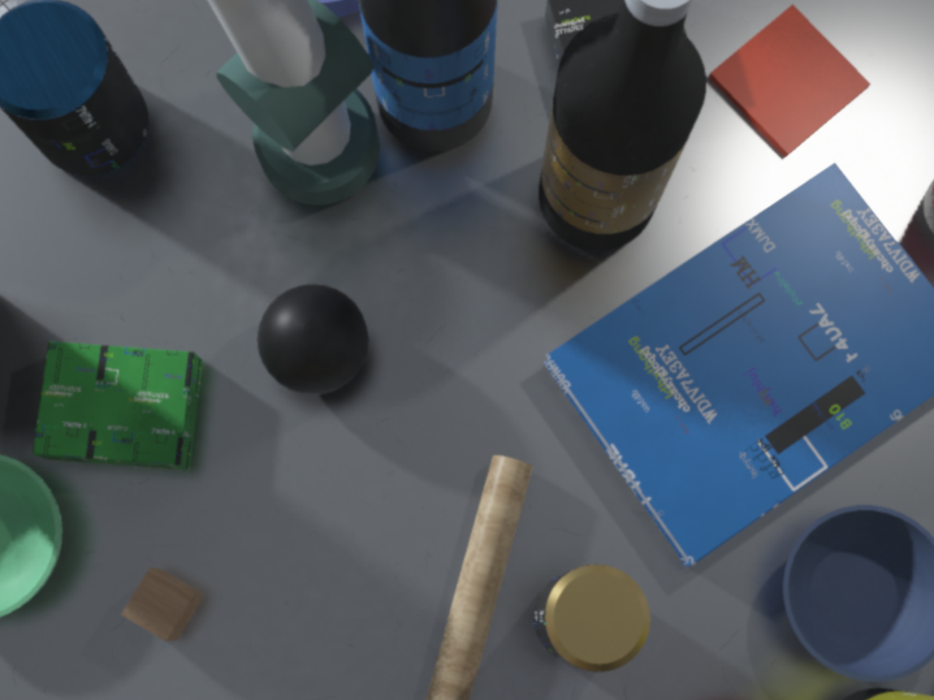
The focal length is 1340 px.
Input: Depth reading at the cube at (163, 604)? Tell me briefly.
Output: Roughly 77.4 cm.
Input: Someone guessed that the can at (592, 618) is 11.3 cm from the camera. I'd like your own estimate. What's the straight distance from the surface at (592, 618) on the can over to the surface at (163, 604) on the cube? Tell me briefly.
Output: approx 26 cm
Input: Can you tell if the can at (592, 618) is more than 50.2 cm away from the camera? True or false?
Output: True
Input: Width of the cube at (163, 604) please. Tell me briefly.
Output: 3.5 cm, roughly.
